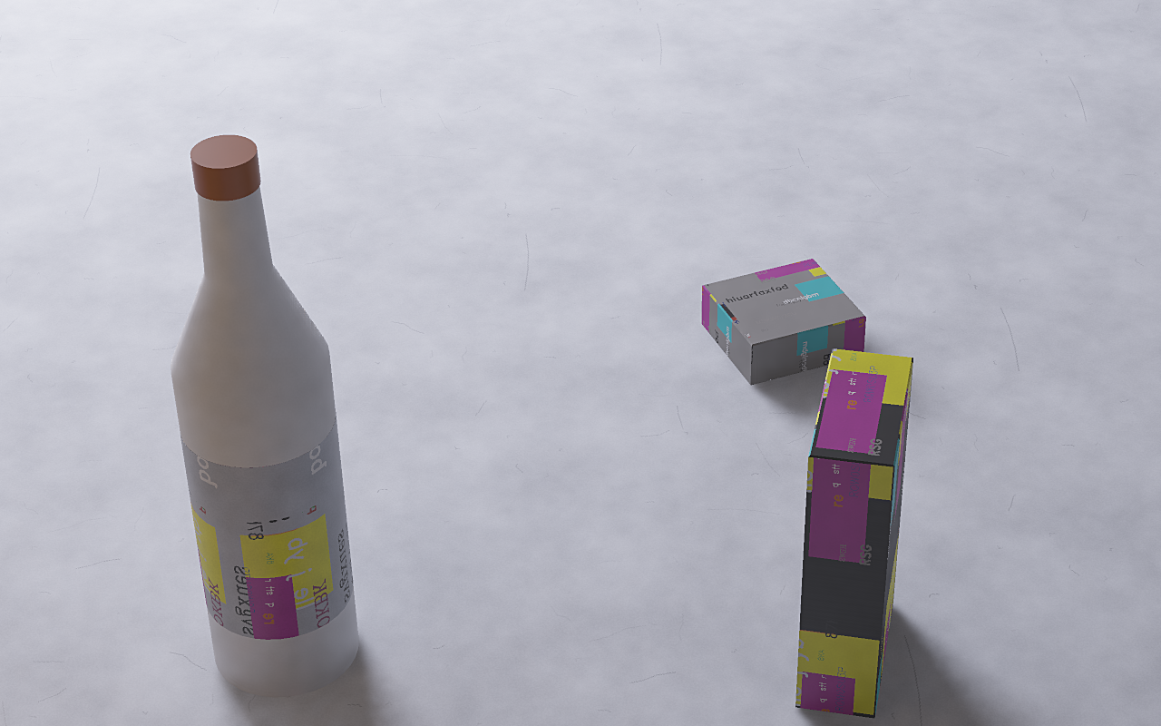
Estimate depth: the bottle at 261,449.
1066 millimeters
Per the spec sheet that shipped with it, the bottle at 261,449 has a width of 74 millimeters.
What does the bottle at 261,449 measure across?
74 millimeters
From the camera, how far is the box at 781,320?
1374 millimeters
